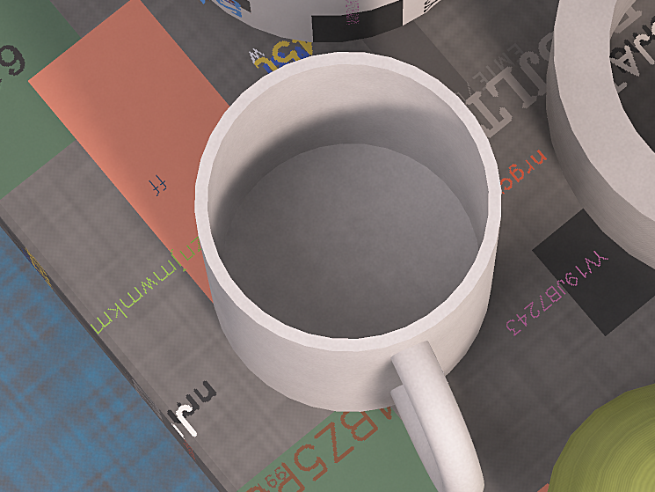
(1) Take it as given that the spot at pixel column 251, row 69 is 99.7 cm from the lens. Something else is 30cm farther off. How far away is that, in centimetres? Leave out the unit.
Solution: 129.7
